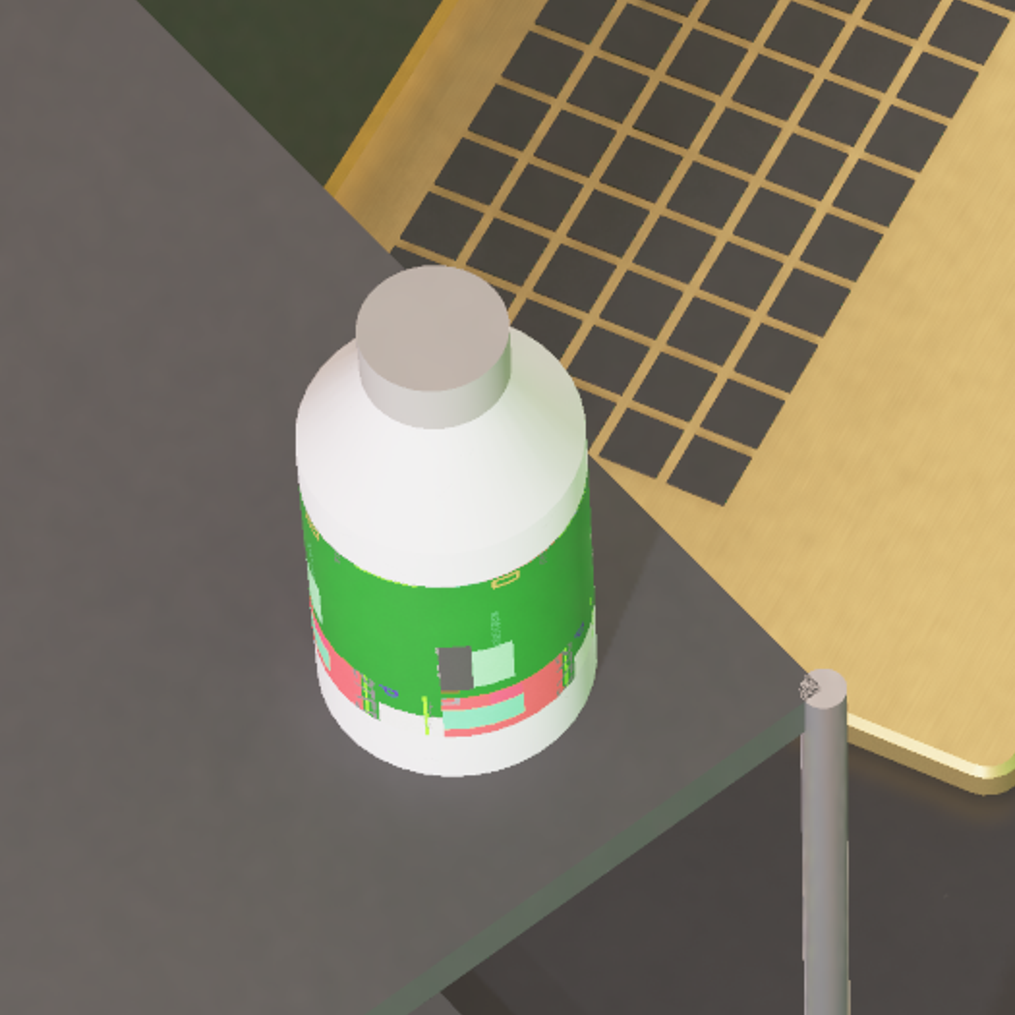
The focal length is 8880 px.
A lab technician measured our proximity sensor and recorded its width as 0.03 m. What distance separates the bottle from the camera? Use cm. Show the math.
Real size: about 5.6 cm
Edges: (305, 529), (588, 511)
Size in pixels = sqrt((588 - 305)^2 + (529 - 511)^2) = 284 px
Depth = focal length * real size / size in pixels = 8880 * 5.6 / 284 = 175.1 cm
